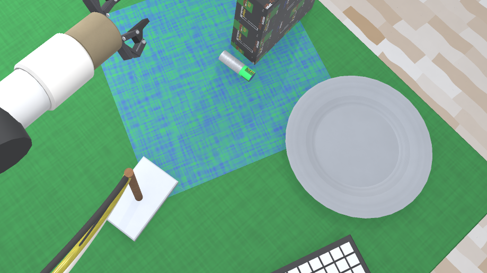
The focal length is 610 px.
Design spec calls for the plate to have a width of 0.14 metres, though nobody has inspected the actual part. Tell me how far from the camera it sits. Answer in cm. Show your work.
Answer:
True size ≈ 25.2 cm
Edge pixels: (305, 93), (413, 200)
Apparent size = √((413 − 305)² + (200 − 93)²) = 152 px
Depth = focal length × true size ÷ apparent size = 610 × 25.2 ÷ 152 = 101.1 cm
